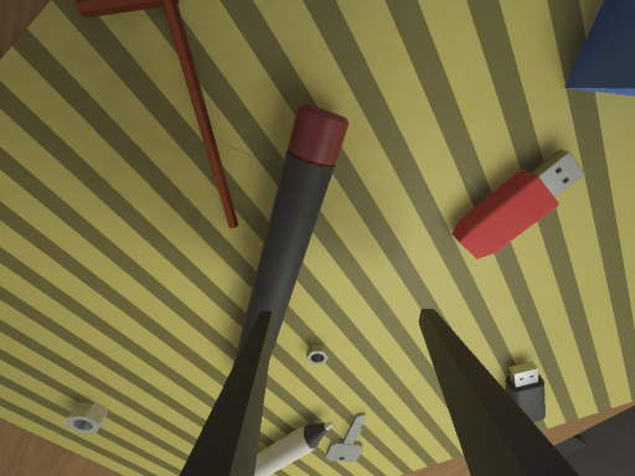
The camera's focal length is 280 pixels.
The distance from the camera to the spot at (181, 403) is 0.166 m.
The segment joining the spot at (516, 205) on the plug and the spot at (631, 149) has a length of 0.046 m.
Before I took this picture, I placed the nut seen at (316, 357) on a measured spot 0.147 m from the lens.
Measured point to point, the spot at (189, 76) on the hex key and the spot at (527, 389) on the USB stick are 0.209 m apart.
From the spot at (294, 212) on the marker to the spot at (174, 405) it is 0.152 m.
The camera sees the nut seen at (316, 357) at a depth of 0.147 m.
